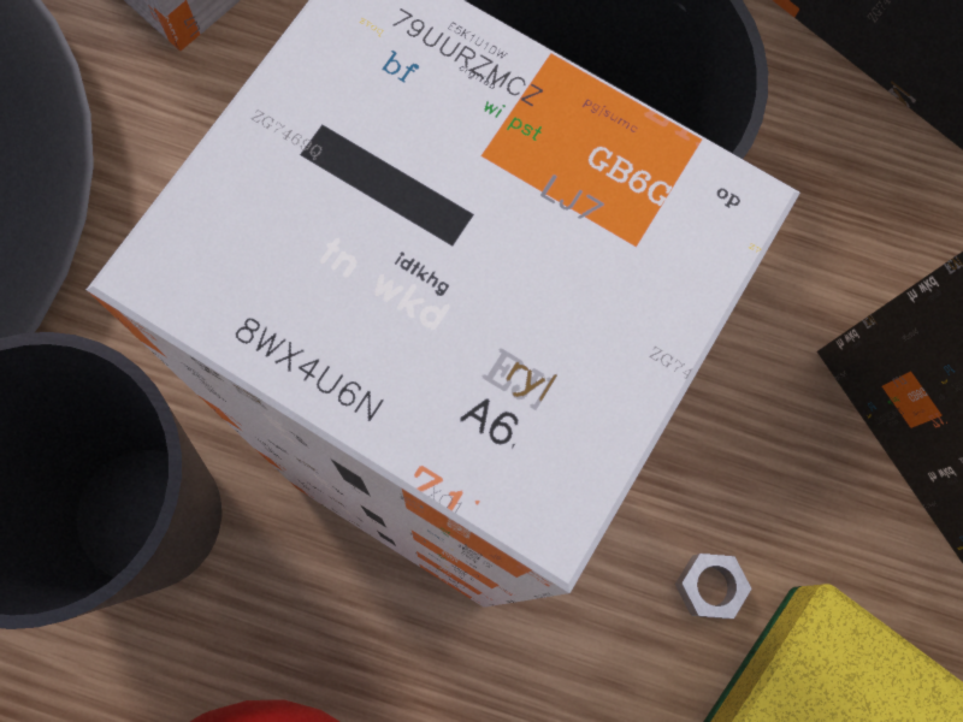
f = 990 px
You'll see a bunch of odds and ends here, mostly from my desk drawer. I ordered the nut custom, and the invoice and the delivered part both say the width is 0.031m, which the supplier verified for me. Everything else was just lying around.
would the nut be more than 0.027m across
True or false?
True
